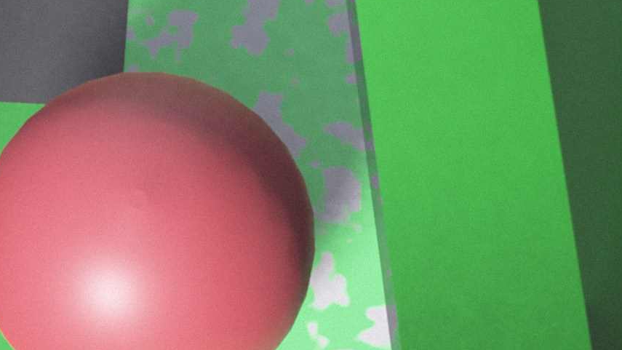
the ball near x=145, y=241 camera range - 325 millimeters
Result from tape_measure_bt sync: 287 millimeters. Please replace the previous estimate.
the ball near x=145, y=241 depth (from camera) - 287 millimeters
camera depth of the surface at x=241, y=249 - 292 millimeters
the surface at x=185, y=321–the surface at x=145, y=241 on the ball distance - 13 millimeters
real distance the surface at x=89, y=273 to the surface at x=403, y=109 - 744 millimeters
